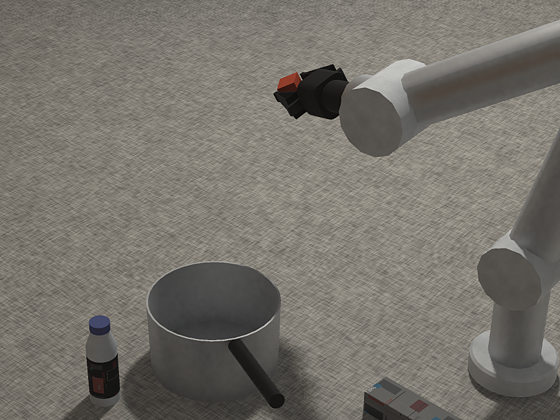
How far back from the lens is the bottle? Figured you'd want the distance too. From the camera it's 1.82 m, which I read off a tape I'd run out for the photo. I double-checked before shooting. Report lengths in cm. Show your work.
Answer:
Depth = 182.0 cm (as stated)
So the depth is 182.0 cm.
